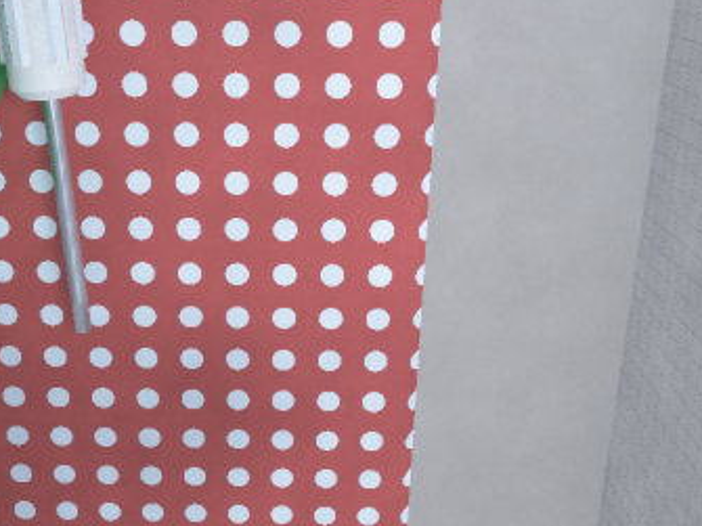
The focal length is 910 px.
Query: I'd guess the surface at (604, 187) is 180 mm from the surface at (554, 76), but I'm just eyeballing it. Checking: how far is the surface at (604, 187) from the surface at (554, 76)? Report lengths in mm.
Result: 137
